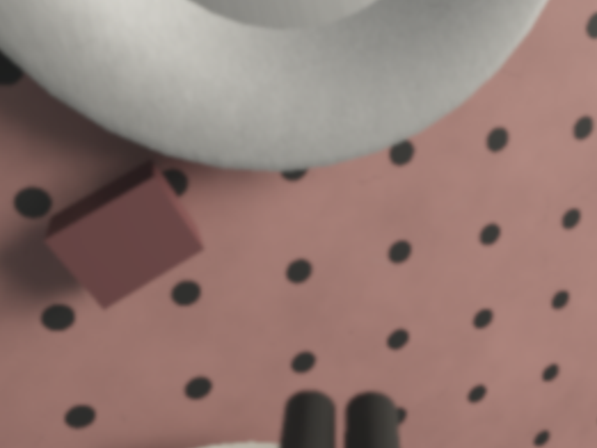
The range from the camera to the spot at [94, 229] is 0.178 m.
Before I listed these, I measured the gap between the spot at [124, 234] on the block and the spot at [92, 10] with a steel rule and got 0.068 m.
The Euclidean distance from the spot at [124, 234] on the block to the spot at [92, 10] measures 0.068 m.
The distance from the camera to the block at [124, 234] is 0.189 m.
